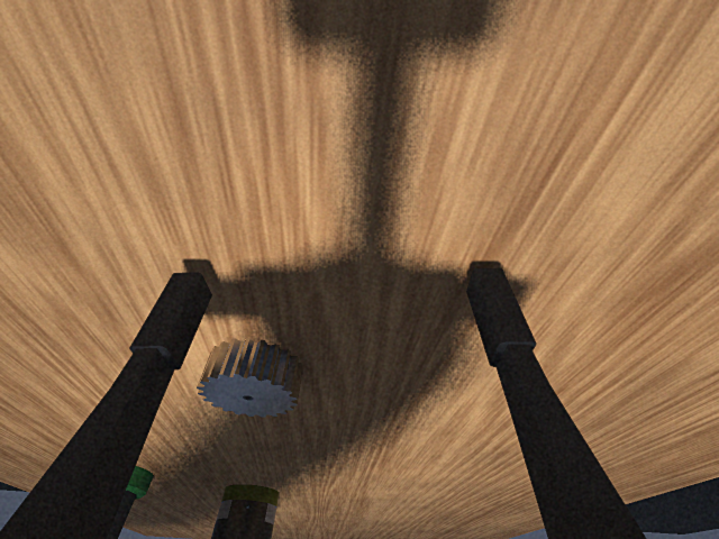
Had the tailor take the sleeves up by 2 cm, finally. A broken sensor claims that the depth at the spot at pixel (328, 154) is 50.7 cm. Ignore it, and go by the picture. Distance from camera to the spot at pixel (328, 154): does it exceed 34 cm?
no
